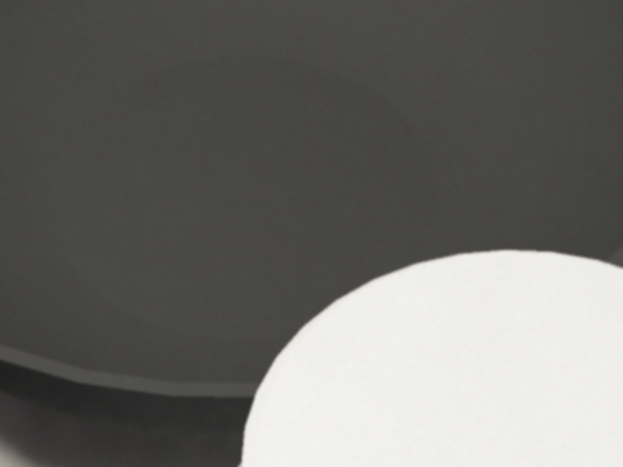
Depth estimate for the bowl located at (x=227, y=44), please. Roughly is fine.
71 centimeters.
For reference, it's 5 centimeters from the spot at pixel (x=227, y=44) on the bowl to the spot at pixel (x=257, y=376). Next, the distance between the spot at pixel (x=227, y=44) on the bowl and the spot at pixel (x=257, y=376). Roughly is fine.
5 centimeters.
